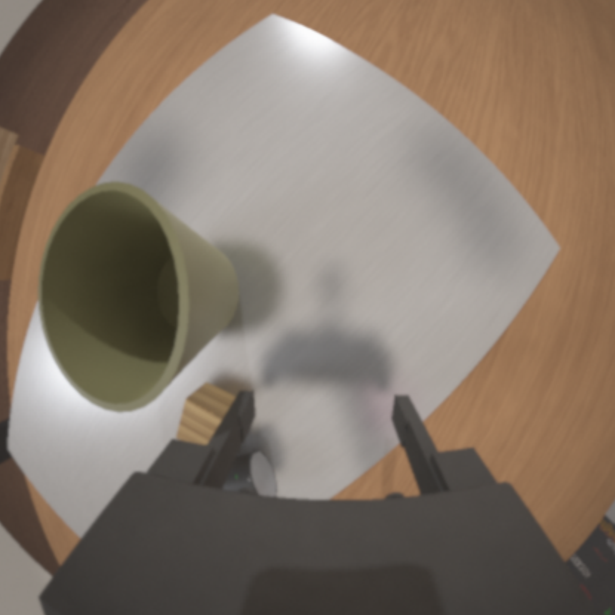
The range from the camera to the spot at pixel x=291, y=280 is 14.7 centimetres.
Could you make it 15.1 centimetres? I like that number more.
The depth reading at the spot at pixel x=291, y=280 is 14.7 centimetres.
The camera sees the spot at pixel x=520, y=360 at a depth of 14.1 centimetres.
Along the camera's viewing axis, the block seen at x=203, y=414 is 12.9 centimetres out.
